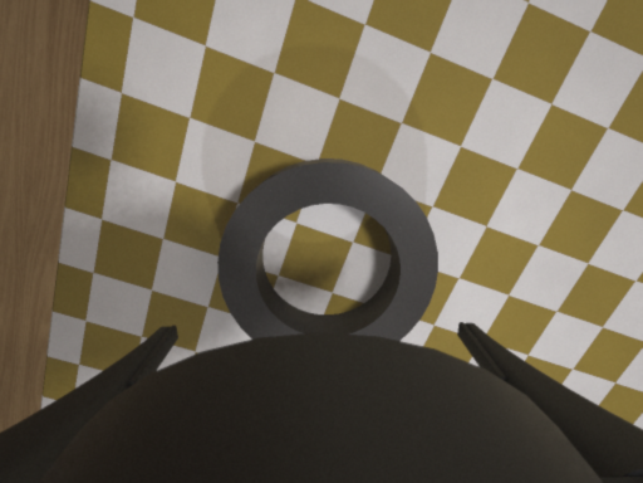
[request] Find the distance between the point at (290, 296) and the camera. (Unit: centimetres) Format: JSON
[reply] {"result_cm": 20.4}
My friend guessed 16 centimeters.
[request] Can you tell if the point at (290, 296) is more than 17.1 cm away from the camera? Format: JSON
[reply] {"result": true}
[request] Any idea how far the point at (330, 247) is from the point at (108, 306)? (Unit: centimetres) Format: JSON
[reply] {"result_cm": 14.2}
